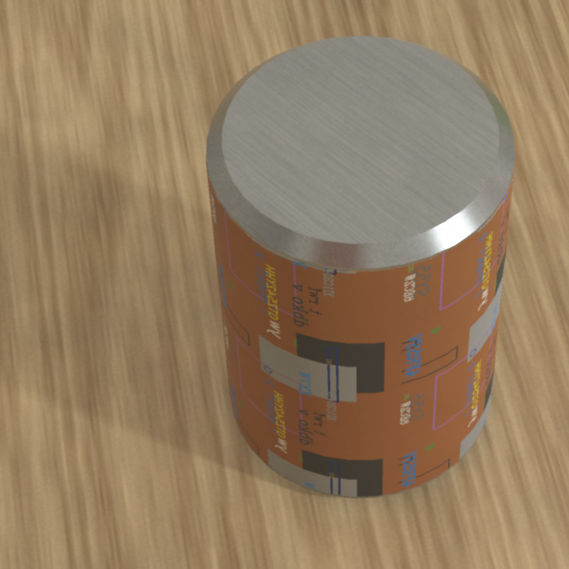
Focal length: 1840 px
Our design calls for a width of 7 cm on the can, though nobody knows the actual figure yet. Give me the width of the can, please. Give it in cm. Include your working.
Depth ≈ 45.3 cm
Edge pixels: (216, 267), (503, 267)
Size in pixels = 503 - 216 = 287 px
Actual size = depth · size in pixels / focal length = 45.3 · 287 / 1840 = 7.1 cm
